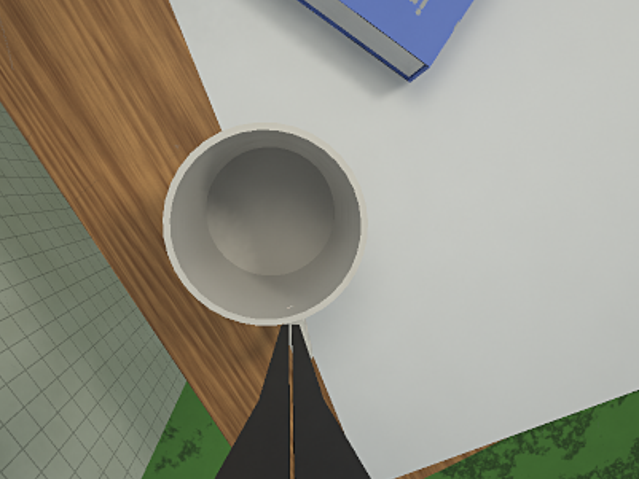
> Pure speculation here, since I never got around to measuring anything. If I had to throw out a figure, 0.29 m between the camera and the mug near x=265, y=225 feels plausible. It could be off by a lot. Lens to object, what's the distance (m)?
around 0.24 m
